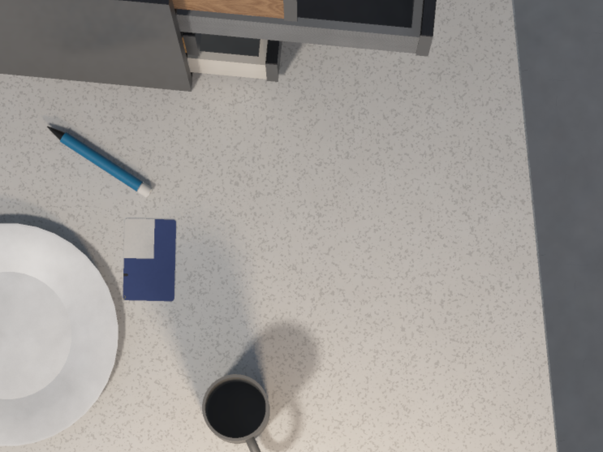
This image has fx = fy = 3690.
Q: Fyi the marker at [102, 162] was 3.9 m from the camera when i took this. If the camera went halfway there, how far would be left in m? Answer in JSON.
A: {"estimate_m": 1.95}
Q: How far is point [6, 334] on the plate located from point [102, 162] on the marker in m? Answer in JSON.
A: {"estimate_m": 0.21}
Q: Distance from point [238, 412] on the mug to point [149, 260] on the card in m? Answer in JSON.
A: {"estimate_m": 0.19}
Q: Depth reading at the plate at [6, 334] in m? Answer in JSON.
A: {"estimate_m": 3.89}
